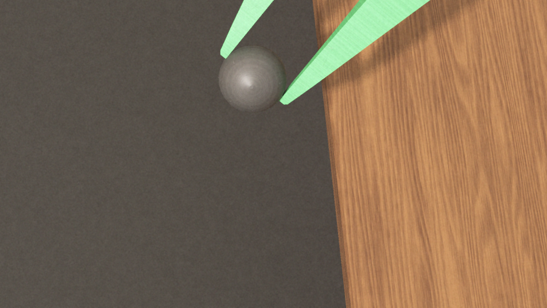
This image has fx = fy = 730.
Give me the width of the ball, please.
3.8 cm
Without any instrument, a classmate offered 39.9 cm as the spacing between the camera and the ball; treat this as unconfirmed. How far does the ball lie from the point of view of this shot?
40.6 cm
